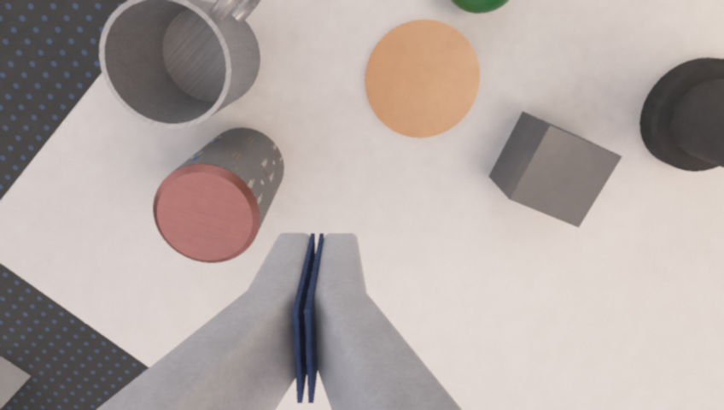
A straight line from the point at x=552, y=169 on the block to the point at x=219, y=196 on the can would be 9 inches long.
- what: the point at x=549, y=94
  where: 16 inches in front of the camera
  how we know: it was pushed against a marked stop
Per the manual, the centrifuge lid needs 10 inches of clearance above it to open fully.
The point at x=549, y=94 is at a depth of 16 inches.
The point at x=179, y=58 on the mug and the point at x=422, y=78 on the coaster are 8 inches apart.
